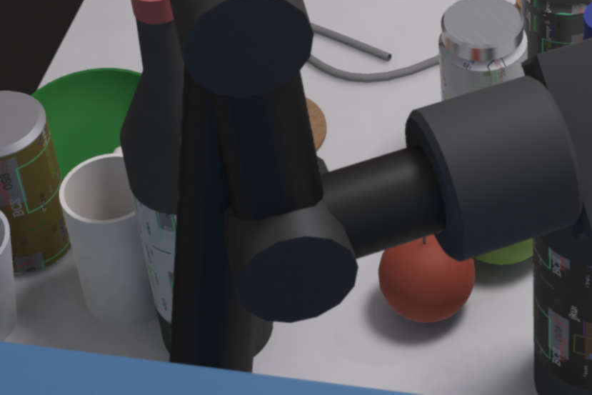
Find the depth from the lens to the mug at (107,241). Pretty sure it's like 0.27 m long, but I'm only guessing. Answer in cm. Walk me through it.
True size ≈ 11.7 cm
Edge pixels: (87, 160), (123, 325)
Size in the image = √((123 - 87)² + (325 - 160)²) = 169 px
Focal length ≈ 1840 px
Distance = focal length · true size / size in the image = 1840 · 11.7 / 169 = 127.4 cm
